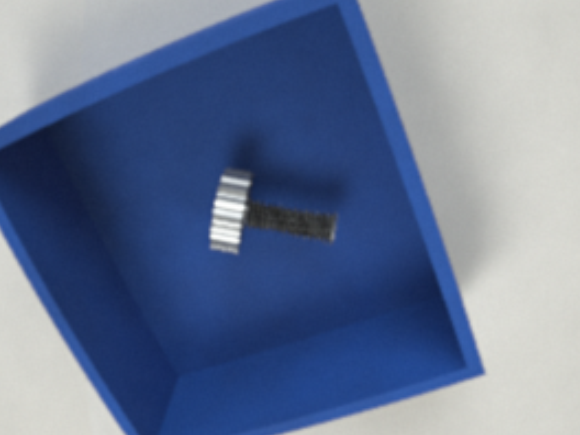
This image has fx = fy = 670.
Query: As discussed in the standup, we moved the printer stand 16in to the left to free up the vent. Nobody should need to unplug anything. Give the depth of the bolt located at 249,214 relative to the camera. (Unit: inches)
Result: Around 9in.
